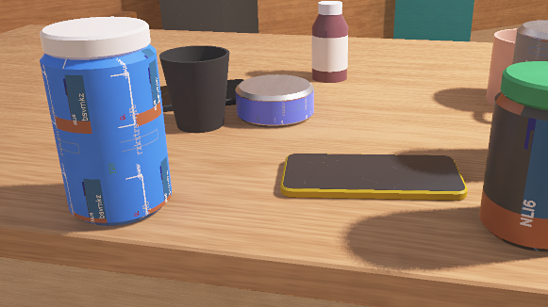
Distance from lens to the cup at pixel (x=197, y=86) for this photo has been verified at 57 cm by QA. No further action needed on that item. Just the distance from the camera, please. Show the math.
Distance from the camera ≈ 57.0 cm (given)
Answer: 57.0 cm
